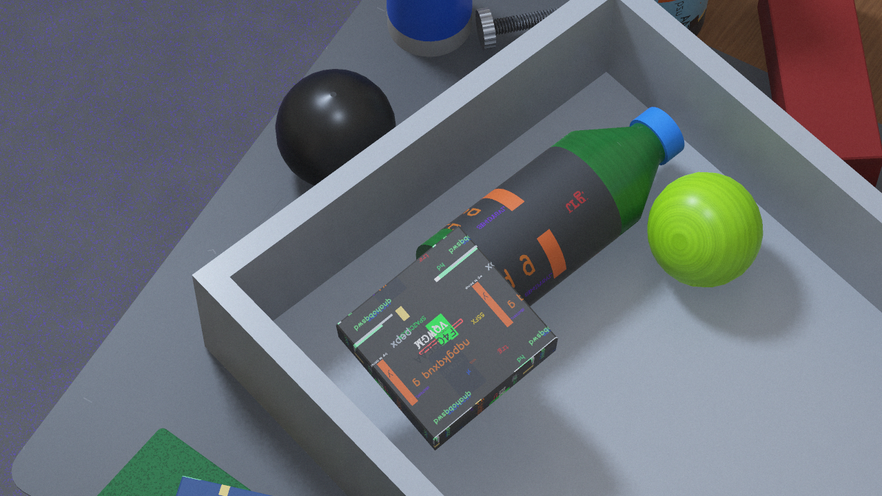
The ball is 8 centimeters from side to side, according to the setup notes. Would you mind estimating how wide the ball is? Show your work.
Actual size ≈ 8.0 cm (given)
Answer: 8.0 cm
